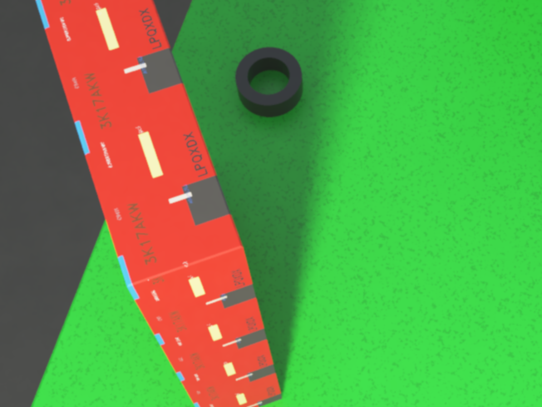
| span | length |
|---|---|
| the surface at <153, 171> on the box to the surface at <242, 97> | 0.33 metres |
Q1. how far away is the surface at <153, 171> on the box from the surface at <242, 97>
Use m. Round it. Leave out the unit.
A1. 0.33

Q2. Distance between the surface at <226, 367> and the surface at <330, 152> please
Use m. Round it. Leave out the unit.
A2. 0.23

